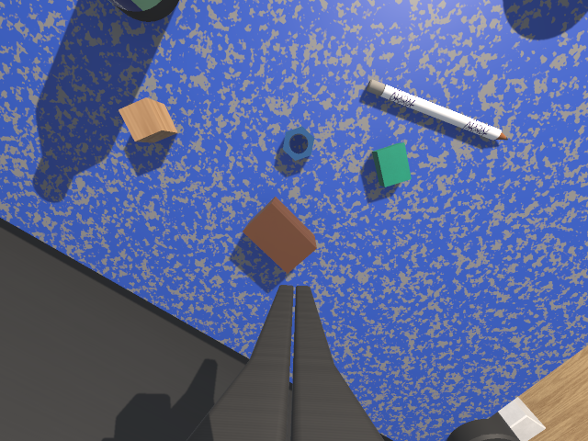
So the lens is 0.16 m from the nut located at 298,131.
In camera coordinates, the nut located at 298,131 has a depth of 0.16 m.
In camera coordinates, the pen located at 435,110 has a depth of 0.157 m.
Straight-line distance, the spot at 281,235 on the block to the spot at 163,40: 0.154 m.
